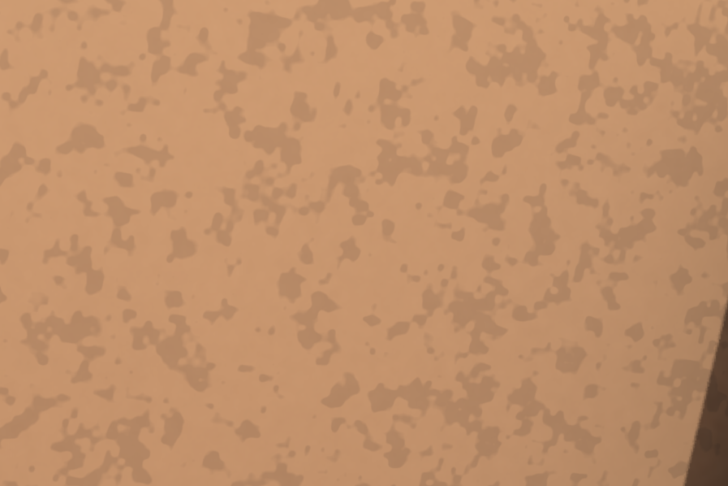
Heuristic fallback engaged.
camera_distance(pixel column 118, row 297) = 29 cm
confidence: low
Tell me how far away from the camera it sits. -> approx. 21 cm
